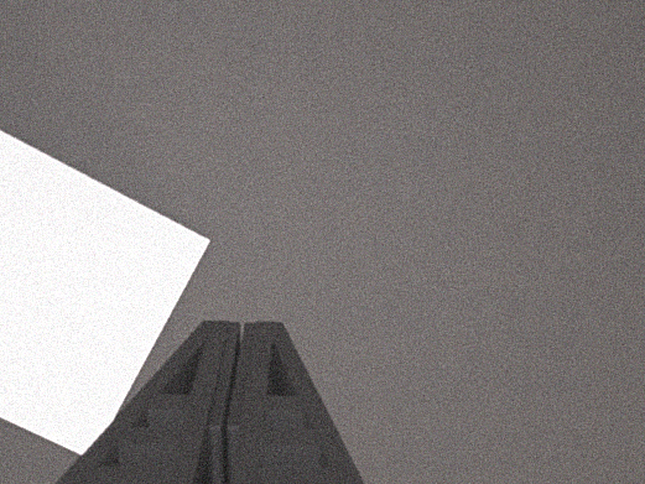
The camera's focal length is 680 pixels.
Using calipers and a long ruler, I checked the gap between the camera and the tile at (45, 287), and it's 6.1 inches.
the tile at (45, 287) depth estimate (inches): 6.1
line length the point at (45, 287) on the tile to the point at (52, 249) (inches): 0.4
